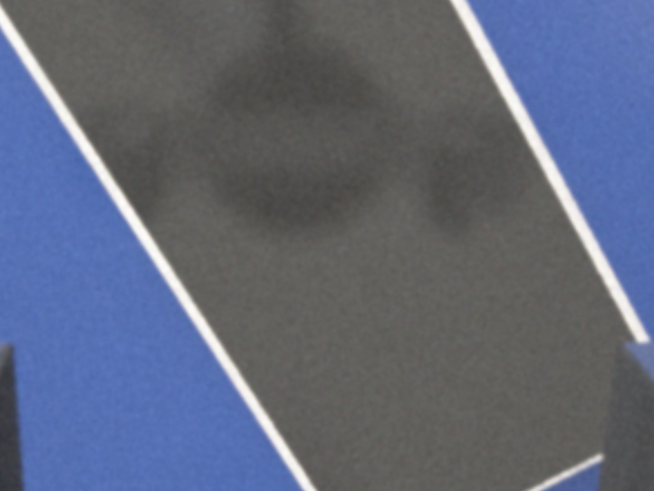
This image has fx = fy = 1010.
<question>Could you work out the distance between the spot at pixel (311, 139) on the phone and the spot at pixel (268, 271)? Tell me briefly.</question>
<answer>Close to 0.026 meters.</answer>
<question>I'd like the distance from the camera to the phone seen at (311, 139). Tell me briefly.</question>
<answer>About 0.178 meters.</answer>
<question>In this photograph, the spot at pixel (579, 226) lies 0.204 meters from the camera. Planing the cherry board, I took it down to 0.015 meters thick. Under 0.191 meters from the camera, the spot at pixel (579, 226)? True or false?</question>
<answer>False.</answer>
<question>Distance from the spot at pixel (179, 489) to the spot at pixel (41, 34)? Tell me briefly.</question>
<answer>I get 0.105 meters.</answer>
